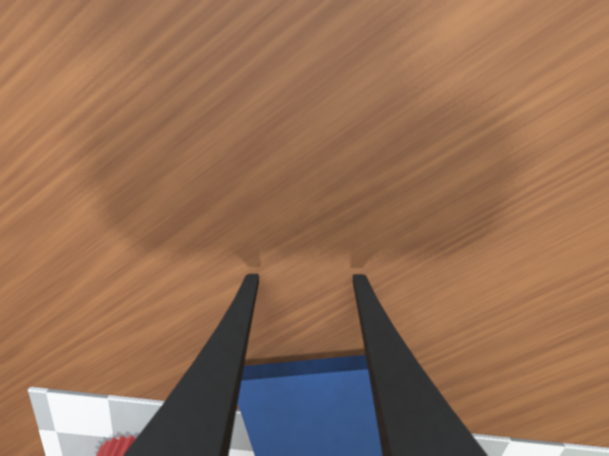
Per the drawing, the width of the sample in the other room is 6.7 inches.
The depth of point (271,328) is 6.6 inches.
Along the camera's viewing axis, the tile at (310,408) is 6.9 inches out.
